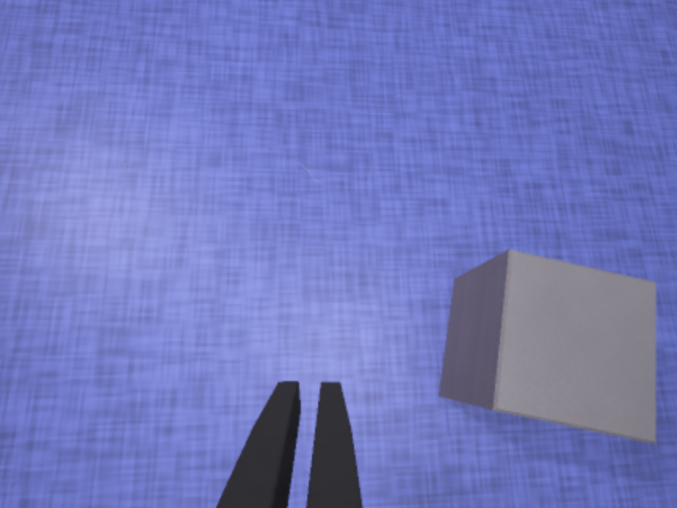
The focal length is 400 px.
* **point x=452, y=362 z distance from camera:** 14.3 cm
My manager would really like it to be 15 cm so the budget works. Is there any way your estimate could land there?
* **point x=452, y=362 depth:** 14.3 cm
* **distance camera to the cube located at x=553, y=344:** 11.1 cm
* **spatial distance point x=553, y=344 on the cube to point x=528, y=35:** 16 cm
